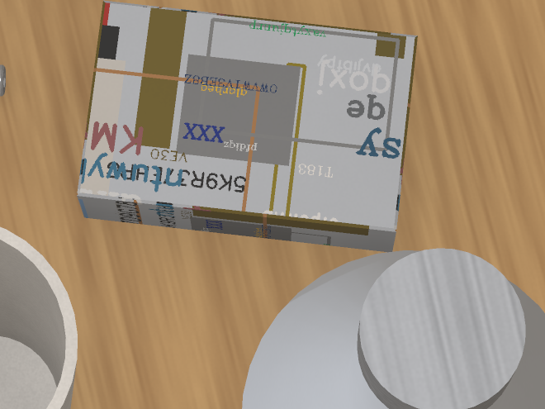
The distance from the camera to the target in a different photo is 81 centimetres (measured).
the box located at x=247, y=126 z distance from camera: 78.3 centimetres.
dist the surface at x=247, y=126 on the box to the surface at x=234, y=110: 0.6 centimetres.
